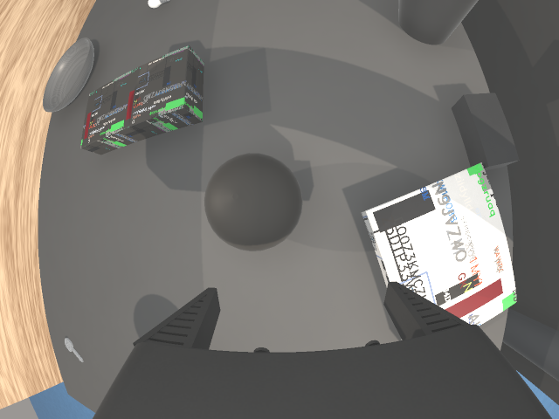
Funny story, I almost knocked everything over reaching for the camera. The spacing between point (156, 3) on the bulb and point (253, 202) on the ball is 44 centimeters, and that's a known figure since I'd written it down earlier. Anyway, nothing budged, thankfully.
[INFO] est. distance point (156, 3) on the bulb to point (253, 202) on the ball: 44 centimeters
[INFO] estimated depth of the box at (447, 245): 19 centimeters
